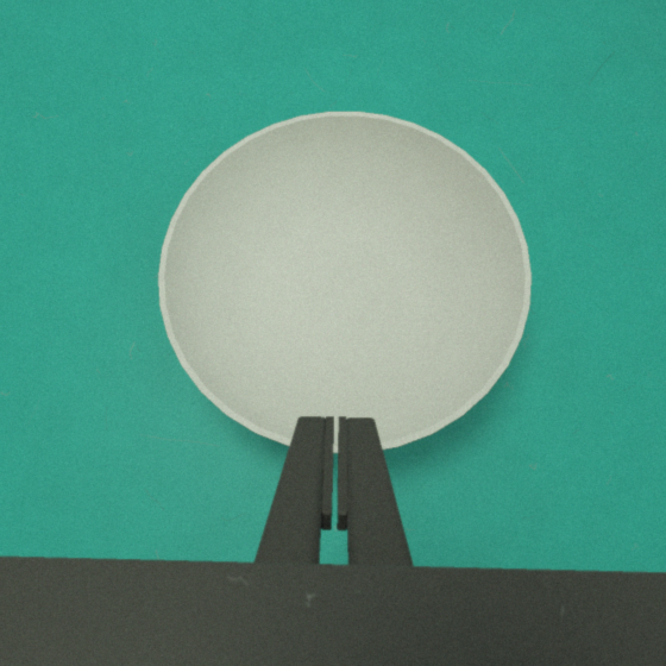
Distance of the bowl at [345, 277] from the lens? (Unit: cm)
28.9 centimetres
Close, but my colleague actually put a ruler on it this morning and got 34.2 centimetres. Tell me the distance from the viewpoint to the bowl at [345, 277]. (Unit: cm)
34.2 centimetres
